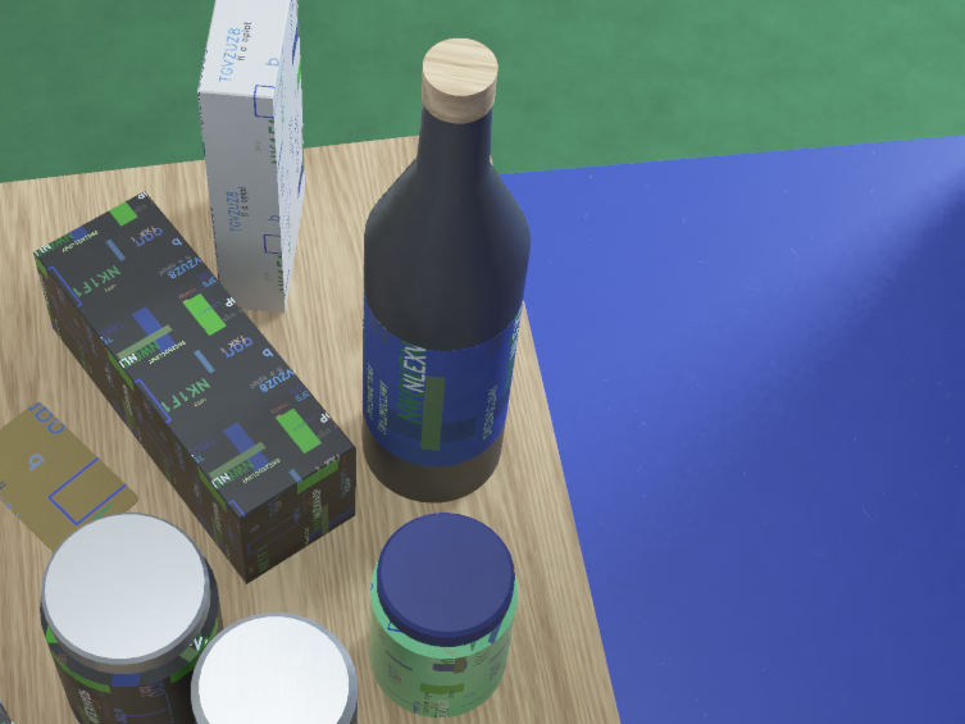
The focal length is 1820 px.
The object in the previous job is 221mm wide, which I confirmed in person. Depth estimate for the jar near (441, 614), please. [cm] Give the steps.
True span ≈ 6.7 cm
Edge pixels: (371, 612), (514, 617)
Span in the image = √((514 - 371)² + (617 - 612)²) = 143 px
Depth = focal length × true span / span in the image = 1820 × 6.7 / 143 = 85.3 cm
